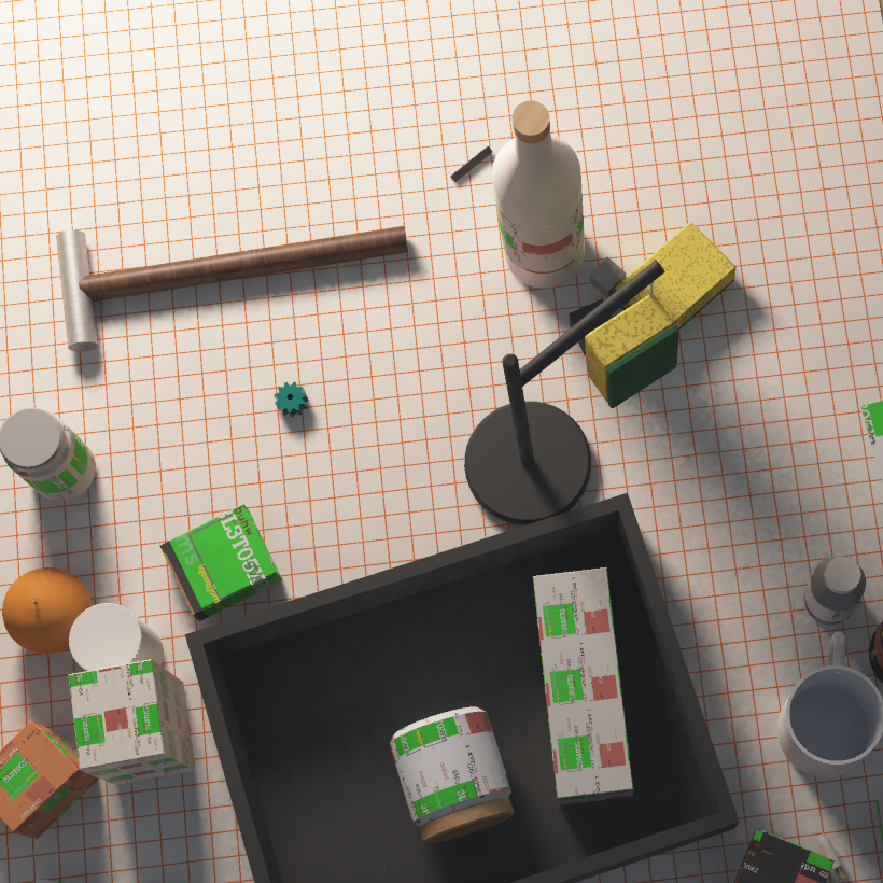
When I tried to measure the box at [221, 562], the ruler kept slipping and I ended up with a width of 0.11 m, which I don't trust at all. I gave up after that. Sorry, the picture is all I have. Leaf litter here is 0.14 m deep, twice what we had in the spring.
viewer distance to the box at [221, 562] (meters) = 1.84
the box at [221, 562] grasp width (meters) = 0.08
